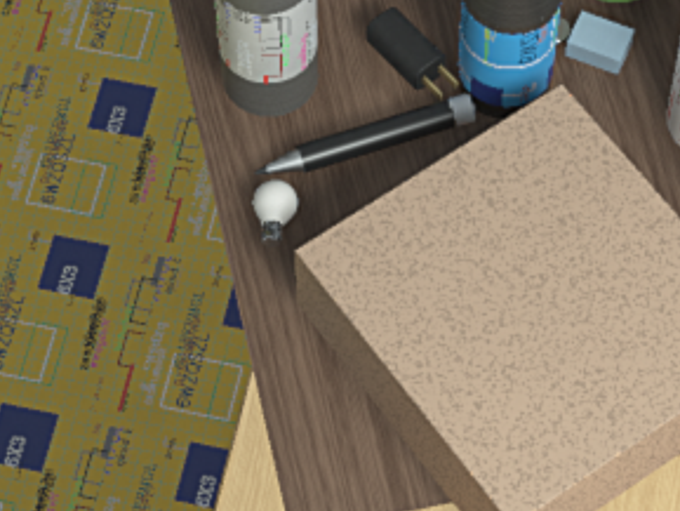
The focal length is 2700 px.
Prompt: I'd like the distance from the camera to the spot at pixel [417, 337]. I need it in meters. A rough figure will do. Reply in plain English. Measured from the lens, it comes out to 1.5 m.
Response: Relative to the camera, the spot at pixel [417, 337] sits at a depth of 1.5 m.

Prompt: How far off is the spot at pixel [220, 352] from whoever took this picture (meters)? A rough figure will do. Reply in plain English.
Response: The spot at pixel [220, 352] sits 2.5 m from the camera.

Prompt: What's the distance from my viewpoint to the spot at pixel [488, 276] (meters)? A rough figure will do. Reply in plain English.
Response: The spot at pixel [488, 276] is at a depth of 1.5 m.

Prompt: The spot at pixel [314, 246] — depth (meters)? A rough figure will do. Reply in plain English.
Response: The distance from the camera to the spot at pixel [314, 246] is 1.5 m.

